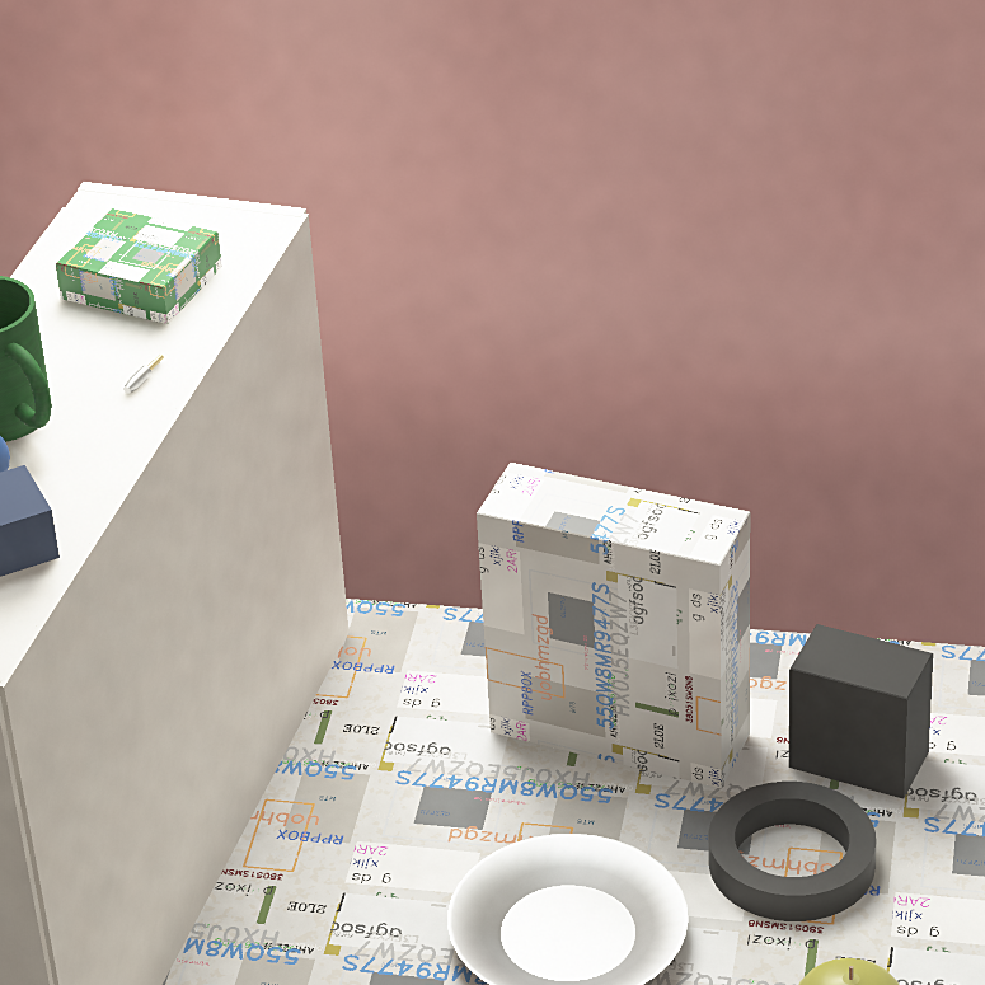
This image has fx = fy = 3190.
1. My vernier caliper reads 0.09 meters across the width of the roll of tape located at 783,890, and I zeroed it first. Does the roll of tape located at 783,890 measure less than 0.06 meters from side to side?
No
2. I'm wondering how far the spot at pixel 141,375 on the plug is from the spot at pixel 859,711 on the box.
It comes to 0.46 meters.
